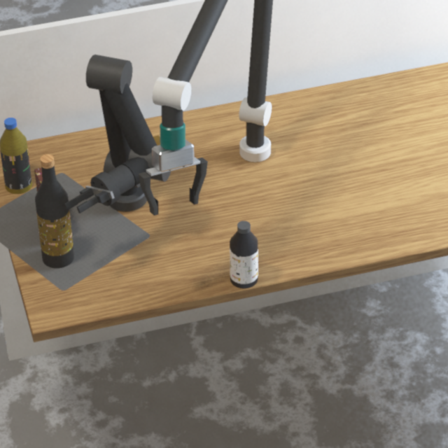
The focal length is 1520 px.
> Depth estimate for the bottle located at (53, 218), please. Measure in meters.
3.45
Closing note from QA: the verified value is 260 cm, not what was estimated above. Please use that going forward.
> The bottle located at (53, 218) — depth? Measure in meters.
2.6
